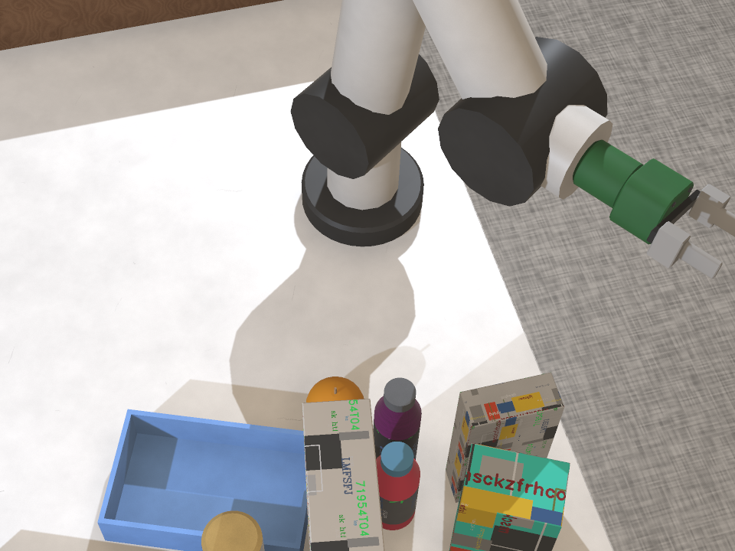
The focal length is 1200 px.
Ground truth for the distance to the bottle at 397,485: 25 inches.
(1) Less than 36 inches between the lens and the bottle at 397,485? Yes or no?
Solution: Yes
